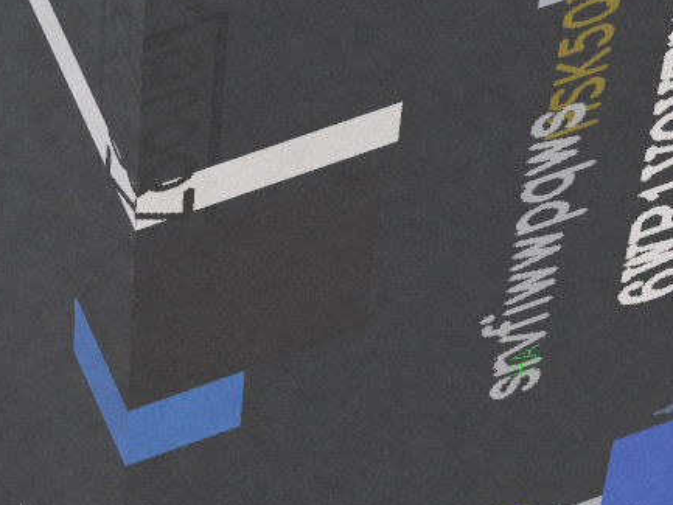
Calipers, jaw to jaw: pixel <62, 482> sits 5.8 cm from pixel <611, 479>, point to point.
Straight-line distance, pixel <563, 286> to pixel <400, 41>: 6.2 cm.
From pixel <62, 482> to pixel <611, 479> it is 5.8 cm.
